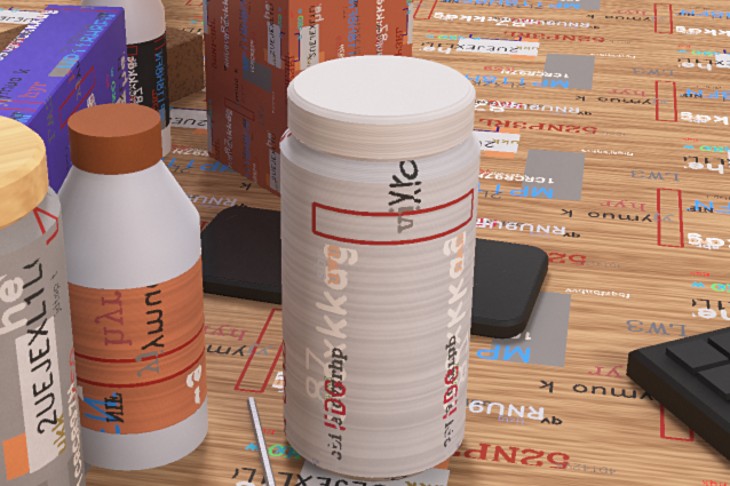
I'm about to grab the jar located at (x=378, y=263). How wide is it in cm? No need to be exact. 6
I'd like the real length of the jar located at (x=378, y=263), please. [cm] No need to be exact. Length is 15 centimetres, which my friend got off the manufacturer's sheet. 15
